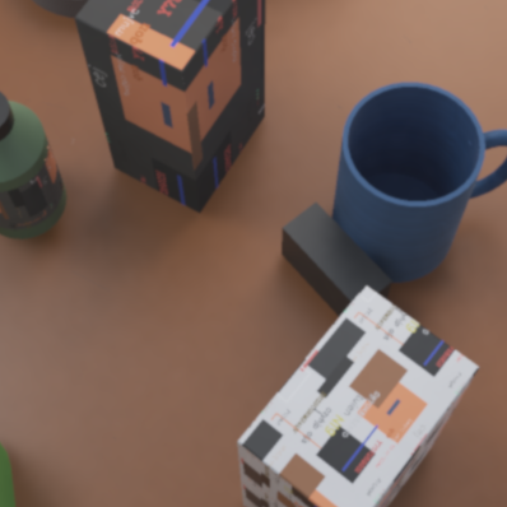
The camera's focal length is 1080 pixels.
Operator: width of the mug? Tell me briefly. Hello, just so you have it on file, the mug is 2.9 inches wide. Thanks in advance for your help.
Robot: Measured across, the mug comes to 2.9 inches.
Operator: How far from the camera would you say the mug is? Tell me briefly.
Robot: The mug has a depth from the camera of 23.8 inches.
